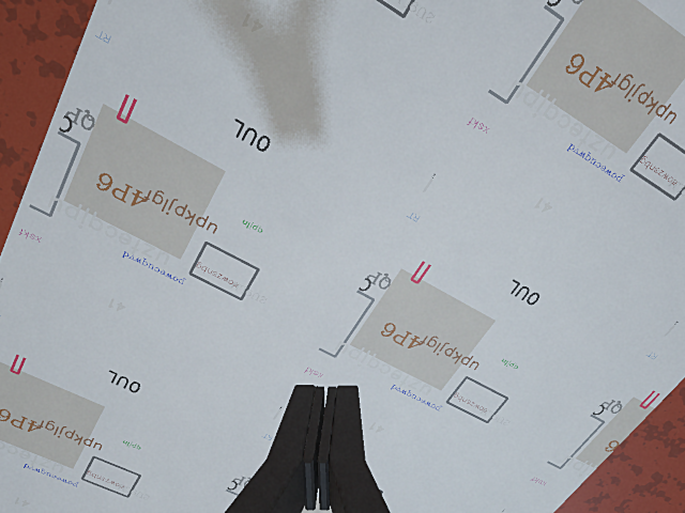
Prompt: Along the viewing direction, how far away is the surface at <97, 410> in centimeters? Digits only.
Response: 19.2

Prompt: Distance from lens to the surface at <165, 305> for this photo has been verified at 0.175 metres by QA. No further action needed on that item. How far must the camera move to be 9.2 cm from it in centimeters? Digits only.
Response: 8.3

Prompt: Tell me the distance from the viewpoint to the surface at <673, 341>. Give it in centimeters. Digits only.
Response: 17.3

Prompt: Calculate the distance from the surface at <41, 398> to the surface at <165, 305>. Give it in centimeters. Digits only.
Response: 5.8

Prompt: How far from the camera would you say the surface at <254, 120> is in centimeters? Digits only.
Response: 15.2

